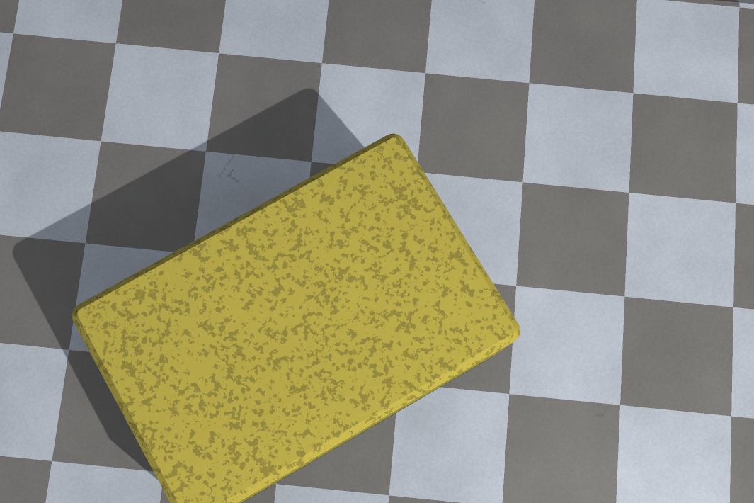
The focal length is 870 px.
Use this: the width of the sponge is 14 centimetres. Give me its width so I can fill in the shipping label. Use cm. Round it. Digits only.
14

